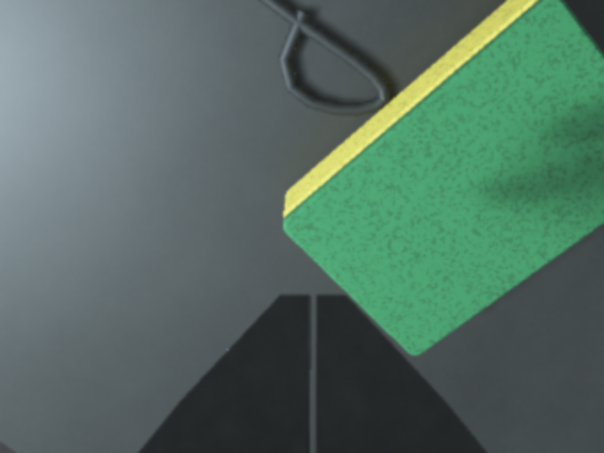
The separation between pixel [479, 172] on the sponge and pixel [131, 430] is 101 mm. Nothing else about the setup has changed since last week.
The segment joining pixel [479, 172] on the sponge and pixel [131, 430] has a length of 101 mm.
